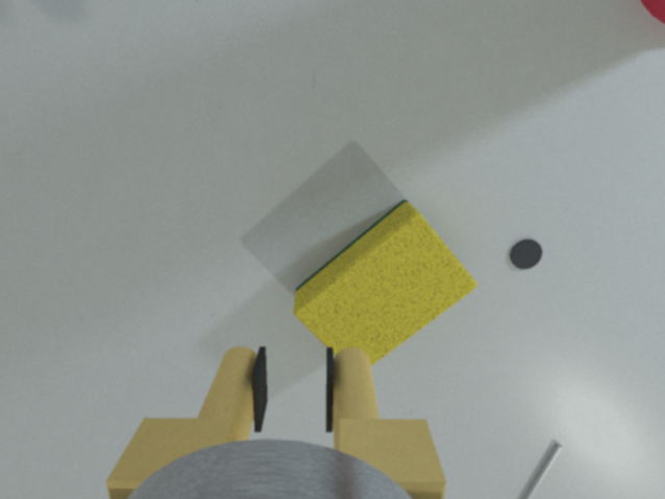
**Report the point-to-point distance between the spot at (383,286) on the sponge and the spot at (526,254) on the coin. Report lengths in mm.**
107 millimetres

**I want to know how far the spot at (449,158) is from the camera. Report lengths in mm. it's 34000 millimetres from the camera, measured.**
It looks closer to 263 millimetres, so I'd double-check that 34000 millimetres.

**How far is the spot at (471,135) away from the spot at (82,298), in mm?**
275 millimetres

